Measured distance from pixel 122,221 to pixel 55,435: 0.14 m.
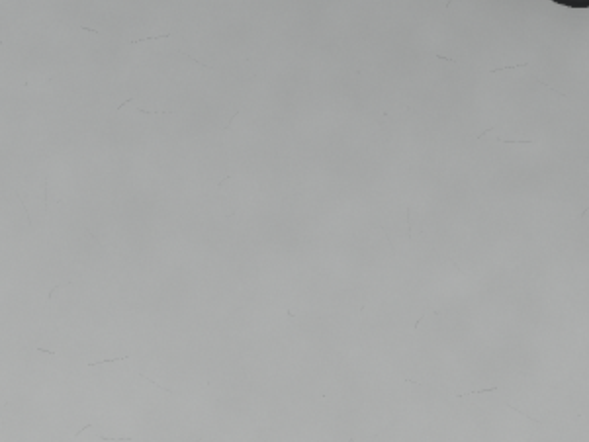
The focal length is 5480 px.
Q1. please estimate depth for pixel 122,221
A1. Approx. 3.17 m.

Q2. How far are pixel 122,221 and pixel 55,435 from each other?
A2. 0.14 m.

